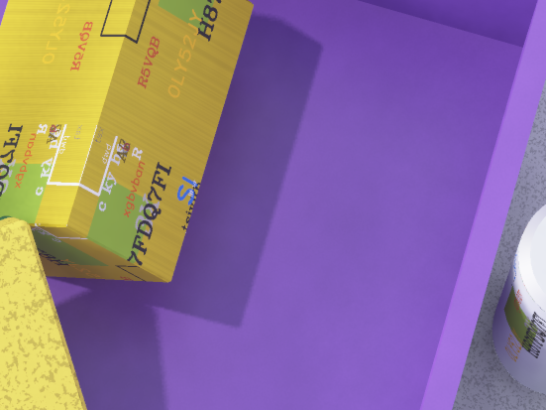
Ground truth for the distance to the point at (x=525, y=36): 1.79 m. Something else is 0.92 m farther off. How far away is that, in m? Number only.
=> 2.71
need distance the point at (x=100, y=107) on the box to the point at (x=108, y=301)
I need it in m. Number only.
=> 0.1
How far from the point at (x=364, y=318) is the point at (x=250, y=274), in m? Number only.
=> 0.04
